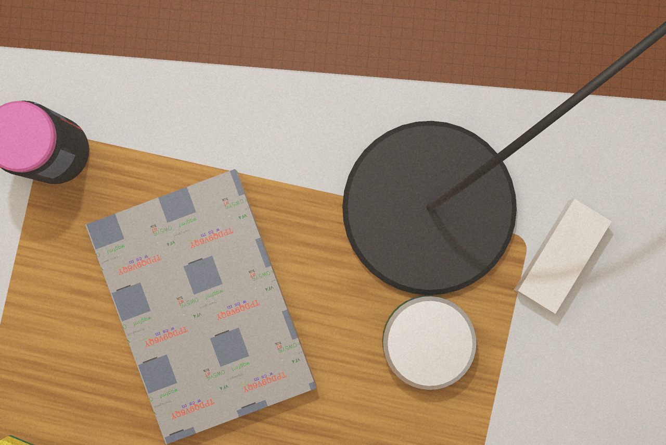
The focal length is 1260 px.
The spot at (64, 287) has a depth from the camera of 1187 millimetres.
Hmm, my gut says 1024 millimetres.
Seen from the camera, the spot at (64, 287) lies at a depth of 1187 millimetres.
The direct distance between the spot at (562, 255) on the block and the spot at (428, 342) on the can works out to 146 millimetres.
